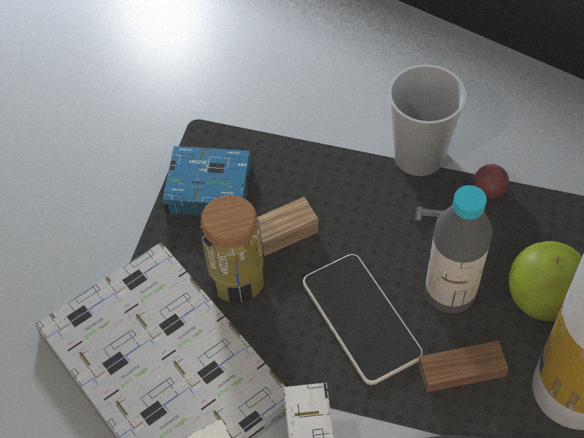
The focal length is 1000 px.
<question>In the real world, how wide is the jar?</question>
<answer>2.3 inches</answer>
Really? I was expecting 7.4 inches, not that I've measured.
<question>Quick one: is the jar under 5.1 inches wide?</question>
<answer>yes</answer>
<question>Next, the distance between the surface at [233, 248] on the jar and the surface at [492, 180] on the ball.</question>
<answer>12.5 inches</answer>
